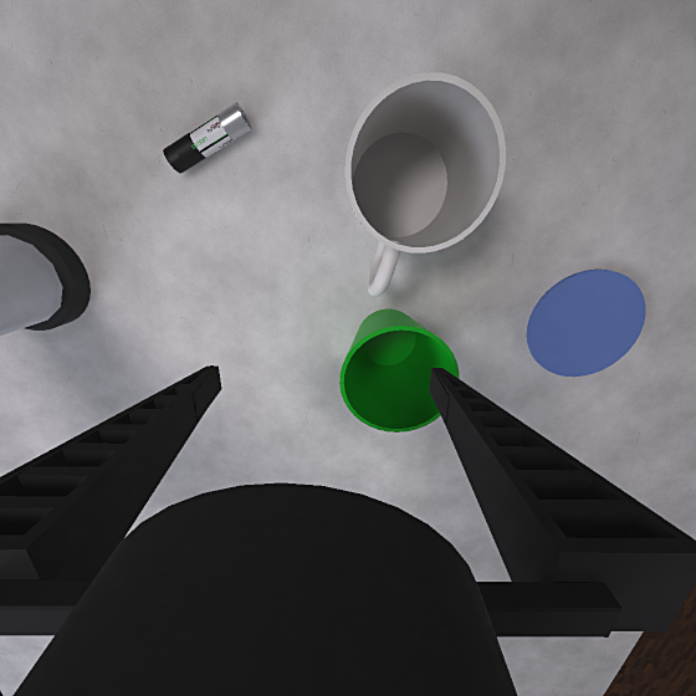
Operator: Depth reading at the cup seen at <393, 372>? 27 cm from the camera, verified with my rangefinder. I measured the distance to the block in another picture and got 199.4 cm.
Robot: 27 cm
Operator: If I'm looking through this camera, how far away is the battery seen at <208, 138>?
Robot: Roughly 21.1 cm
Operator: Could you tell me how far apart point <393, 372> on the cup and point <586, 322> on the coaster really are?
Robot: Roughly 15.7 cm
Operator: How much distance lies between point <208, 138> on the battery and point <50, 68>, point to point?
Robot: Roughly 11.2 cm
